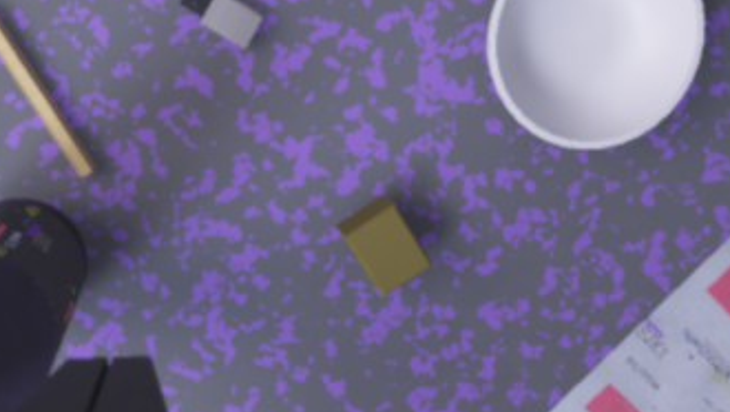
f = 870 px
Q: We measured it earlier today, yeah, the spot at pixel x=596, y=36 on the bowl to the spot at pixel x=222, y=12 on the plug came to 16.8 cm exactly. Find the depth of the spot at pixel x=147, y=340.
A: 39.9 cm
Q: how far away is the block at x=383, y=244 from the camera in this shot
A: 38.8 cm
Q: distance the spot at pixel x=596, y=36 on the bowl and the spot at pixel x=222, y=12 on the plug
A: 16.8 cm
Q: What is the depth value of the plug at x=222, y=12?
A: 37.2 cm
